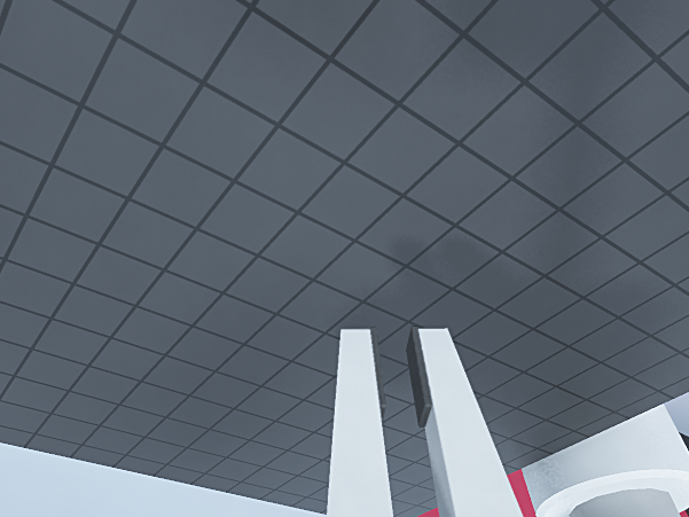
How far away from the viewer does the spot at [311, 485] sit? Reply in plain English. It's about 34.1 cm away.
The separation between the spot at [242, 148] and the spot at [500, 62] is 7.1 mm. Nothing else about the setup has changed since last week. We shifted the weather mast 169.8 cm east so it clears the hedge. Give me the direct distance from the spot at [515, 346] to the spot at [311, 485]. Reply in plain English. I'd say 15.8 cm.
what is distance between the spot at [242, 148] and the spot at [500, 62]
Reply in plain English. Roughly 7.1 cm. The 7.1 mm figure must have the wrong number or unit.
